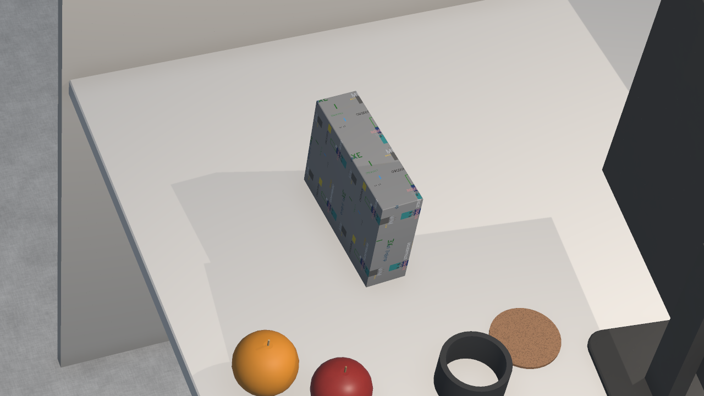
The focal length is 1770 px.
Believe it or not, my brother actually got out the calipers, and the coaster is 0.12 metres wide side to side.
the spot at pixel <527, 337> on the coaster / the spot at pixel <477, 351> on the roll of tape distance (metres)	0.1
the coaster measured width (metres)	0.12
